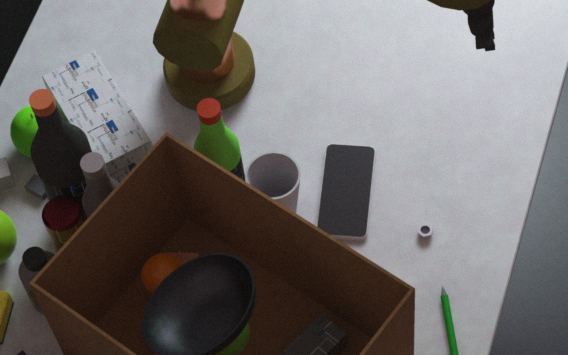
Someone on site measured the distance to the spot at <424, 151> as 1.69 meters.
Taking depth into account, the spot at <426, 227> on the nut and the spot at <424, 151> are 0.1 meters apart.
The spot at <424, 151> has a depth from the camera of 1.69 meters.
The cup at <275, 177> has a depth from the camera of 1.65 meters.
